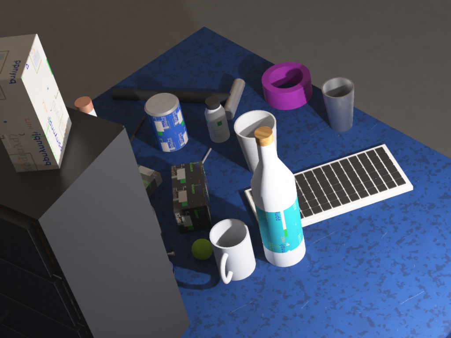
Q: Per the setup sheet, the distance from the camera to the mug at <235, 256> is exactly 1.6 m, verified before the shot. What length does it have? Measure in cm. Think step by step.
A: Distance from the camera ≈ 160.0 cm (as stated)
Endpoints: (225, 220), (240, 279)
Size in the image = √((240 − 225)² + (279 − 220)²) = 61 px
Focal length ≈ 870 px
True size = distance from the camera × size in the image / focal length = 160.0 × 61 / 870 = 11.2 cm
